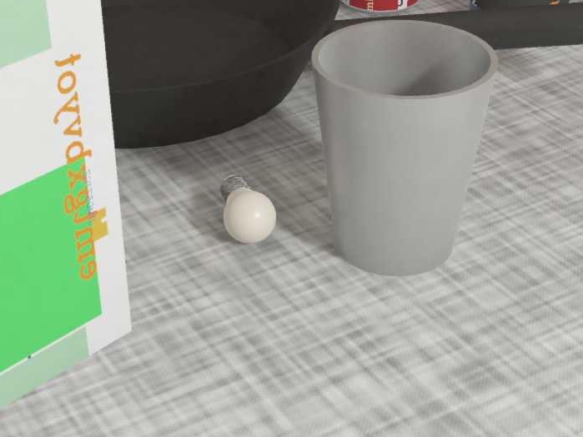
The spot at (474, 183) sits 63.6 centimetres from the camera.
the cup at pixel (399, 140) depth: 51.5 centimetres.
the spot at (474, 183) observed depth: 63.6 centimetres.
